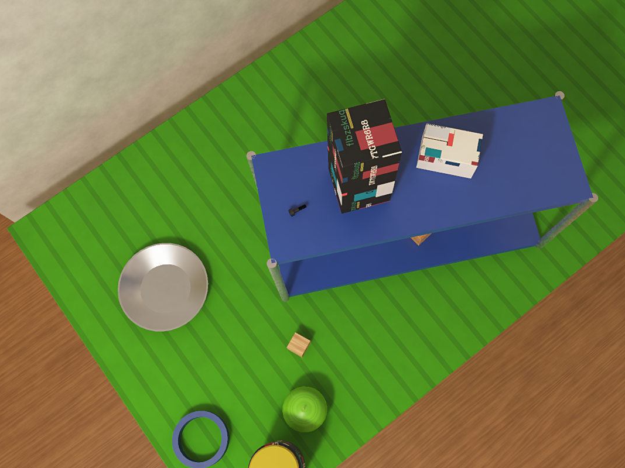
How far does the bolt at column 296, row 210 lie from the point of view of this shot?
The range from the camera to the bolt at column 296, row 210 is 102.1cm.
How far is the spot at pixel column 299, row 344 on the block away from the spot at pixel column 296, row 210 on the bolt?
The straight-line distance between the spot at pixel column 299, row 344 on the block and the spot at pixel column 296, row 210 on the bolt is 31.3cm.
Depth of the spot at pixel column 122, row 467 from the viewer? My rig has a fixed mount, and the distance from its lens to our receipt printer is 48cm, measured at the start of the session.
Along the camera's viewing axis, the spot at pixel column 122, row 467 is 211.3cm out.
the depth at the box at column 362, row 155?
Measured from the camera, the box at column 362, row 155 is 84.2cm away.
